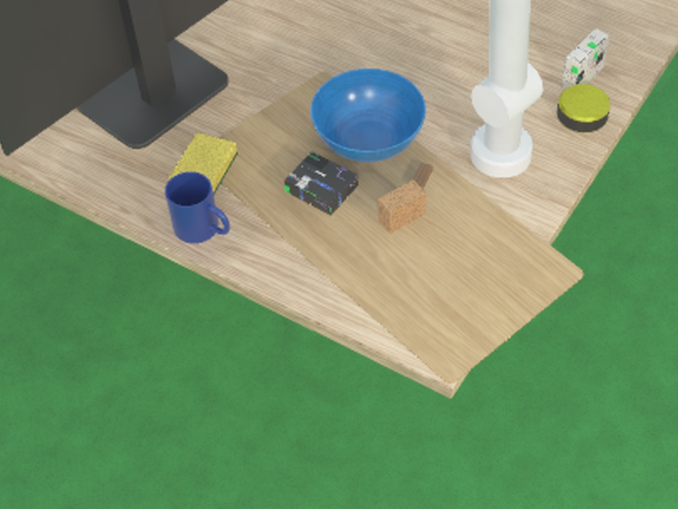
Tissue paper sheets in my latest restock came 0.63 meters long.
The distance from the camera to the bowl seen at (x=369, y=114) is 2.1 meters.
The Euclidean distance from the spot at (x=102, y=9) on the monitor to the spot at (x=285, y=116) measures 0.3 meters.
